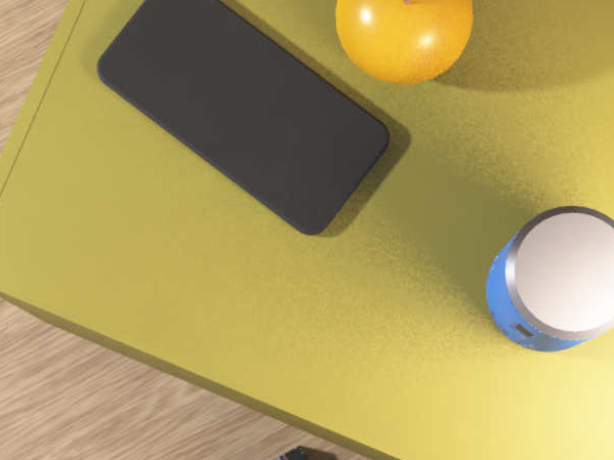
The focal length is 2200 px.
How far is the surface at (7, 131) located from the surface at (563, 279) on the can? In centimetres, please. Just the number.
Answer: 65.2
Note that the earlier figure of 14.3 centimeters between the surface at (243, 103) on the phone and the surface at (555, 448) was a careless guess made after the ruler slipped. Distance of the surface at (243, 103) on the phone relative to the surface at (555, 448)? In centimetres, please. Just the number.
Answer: 25.1
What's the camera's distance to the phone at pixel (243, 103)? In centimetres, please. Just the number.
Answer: 119.7
